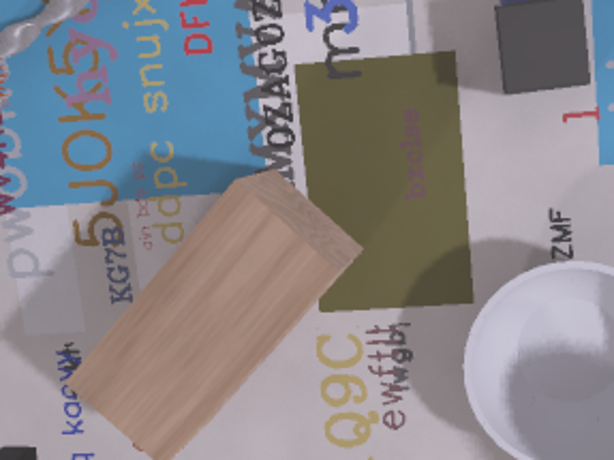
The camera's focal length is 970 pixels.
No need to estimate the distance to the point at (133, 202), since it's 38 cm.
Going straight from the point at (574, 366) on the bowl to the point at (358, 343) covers 8 cm.
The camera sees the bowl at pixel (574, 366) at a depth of 35 cm.
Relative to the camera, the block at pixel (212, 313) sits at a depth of 33 cm.
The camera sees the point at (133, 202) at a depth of 38 cm.
